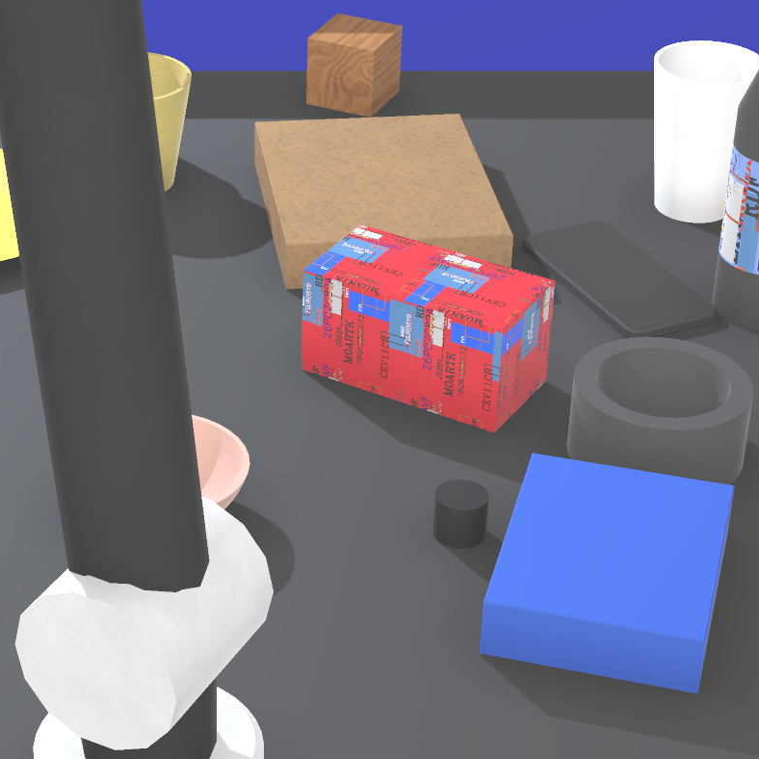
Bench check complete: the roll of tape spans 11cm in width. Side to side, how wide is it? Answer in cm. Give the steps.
Physical span = 11.0 cm (from the question)
Answer: 11.0 cm
